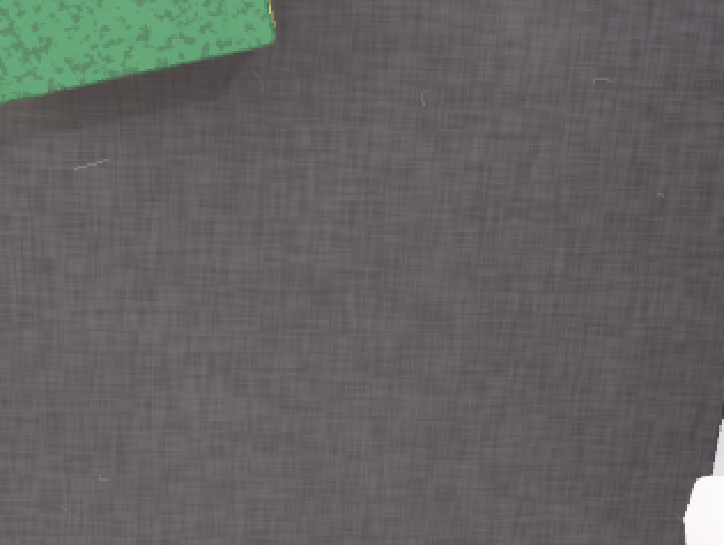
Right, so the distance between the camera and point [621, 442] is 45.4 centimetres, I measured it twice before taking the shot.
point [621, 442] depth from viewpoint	45.4 centimetres
